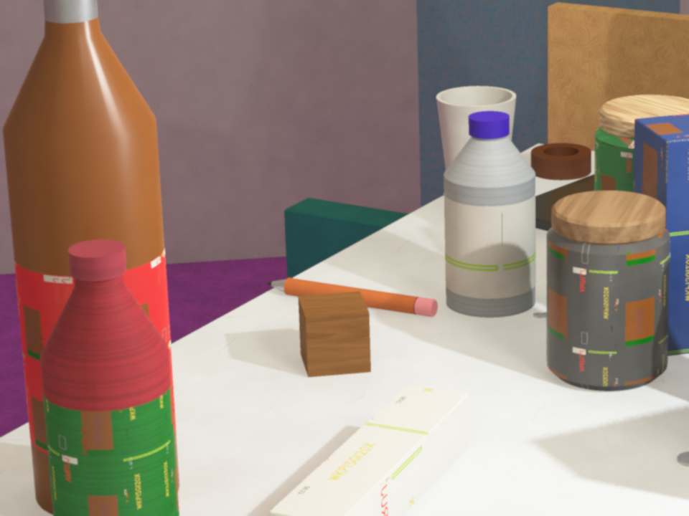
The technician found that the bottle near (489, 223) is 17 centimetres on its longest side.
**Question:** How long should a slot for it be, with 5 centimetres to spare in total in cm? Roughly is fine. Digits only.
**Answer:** 22

